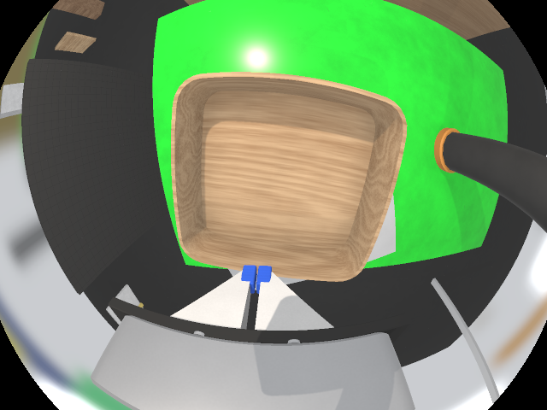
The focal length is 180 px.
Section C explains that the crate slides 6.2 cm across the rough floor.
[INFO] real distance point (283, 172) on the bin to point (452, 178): 37.2 cm
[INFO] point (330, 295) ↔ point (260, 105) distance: 143.5 cm
